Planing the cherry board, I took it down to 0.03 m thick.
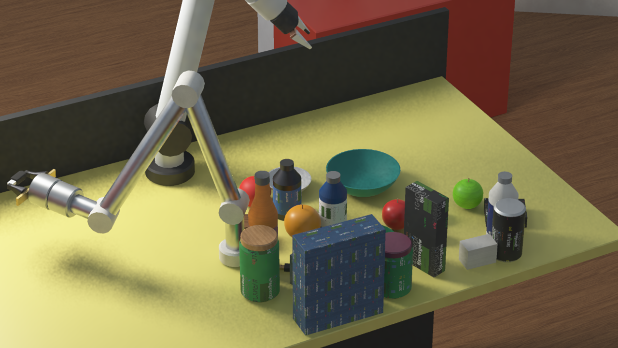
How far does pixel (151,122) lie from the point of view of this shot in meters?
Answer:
The depth is 3.63 m.
